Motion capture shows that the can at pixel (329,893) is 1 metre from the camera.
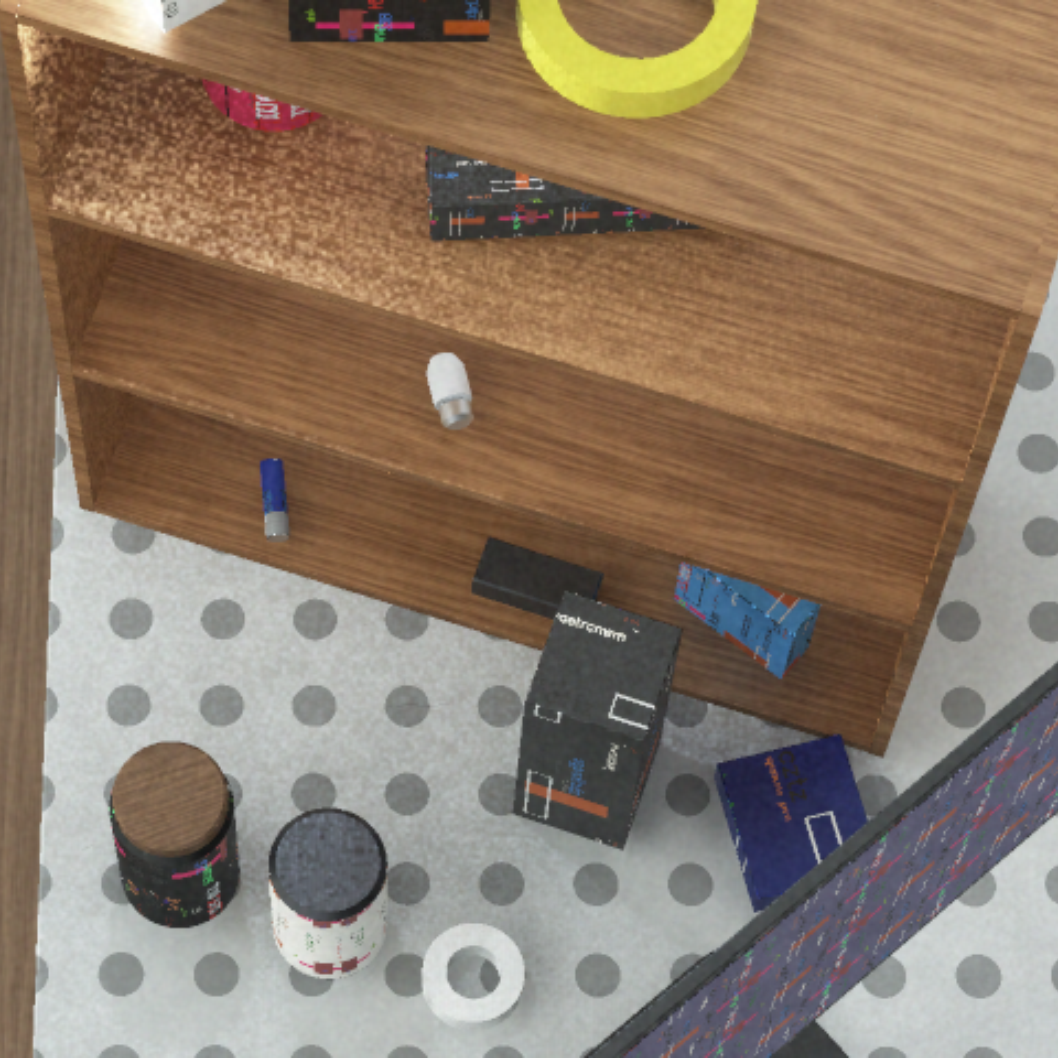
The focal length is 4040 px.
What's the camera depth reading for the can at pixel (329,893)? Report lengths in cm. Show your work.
Depth = 100.0 cm, as given
There's nothing to calculate: the depth is 100.0 cm.
